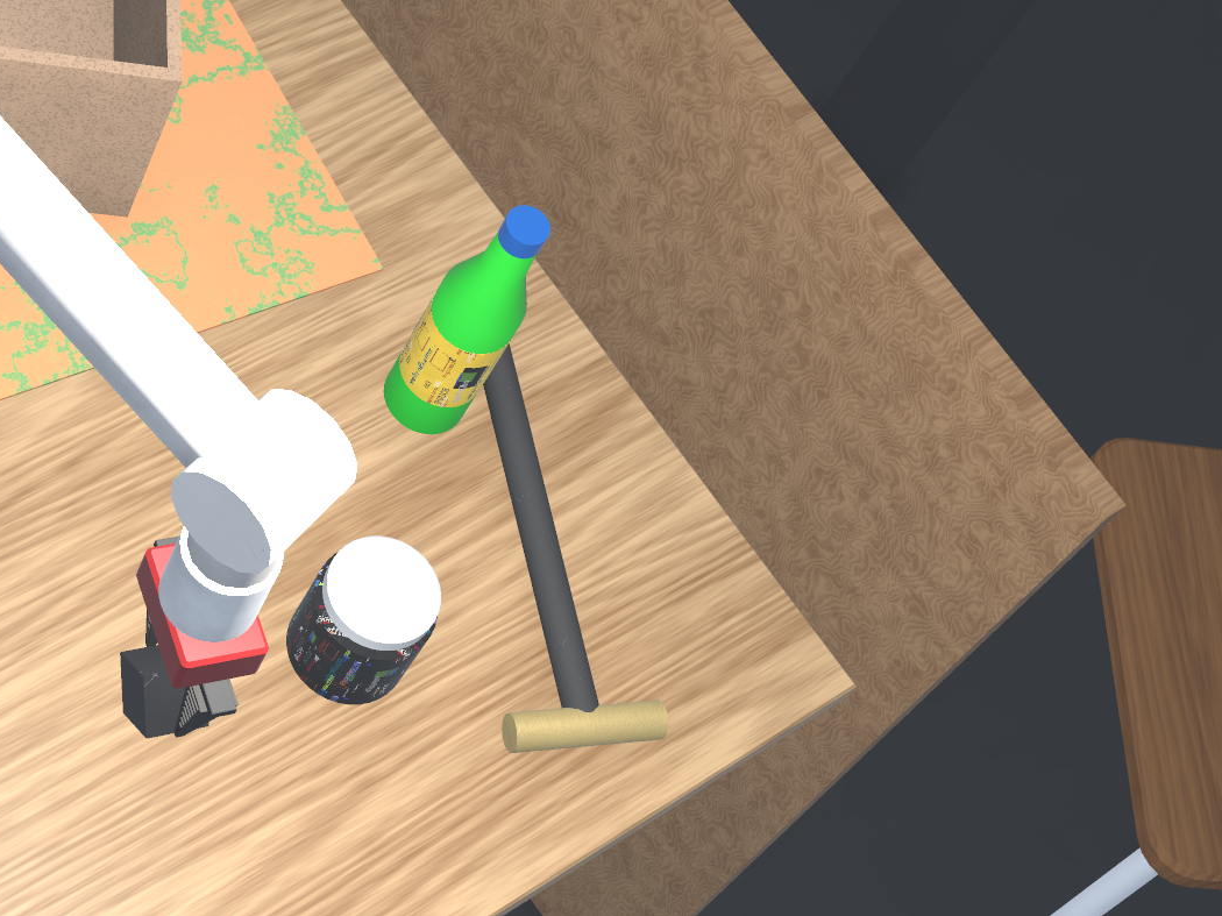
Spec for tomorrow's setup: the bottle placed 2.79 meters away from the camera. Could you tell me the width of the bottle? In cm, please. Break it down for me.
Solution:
Depth ~ 214.6 cm
Endpoints: (434, 295), (509, 340)
Apparent size = sqrt((509 - 434)**2 + (340 - 295)**2) = 87 px
Focal length ~ 3230 px
Real size = depth * apparent size / focal length = 214.6 * 87 / 3230 = 5.8 cm
